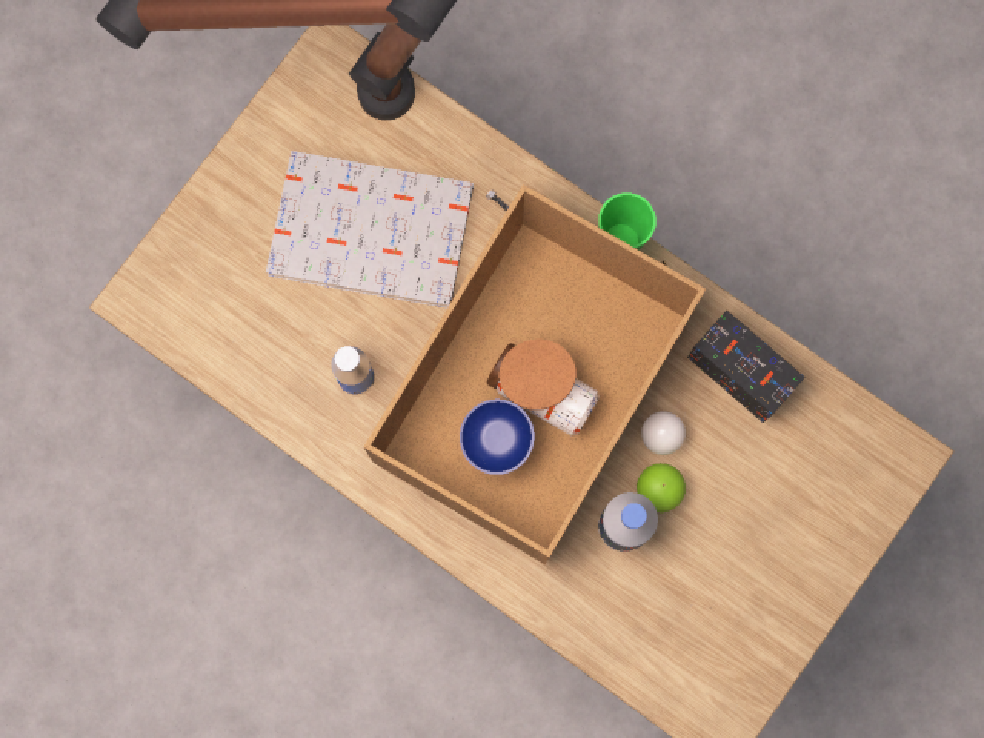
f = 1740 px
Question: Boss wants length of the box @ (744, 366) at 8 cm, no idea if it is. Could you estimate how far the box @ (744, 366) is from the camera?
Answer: Roughly 220 cm

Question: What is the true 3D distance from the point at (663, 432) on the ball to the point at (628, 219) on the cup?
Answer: Roughly 29 cm

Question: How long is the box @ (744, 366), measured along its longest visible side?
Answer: Roughly 13 cm

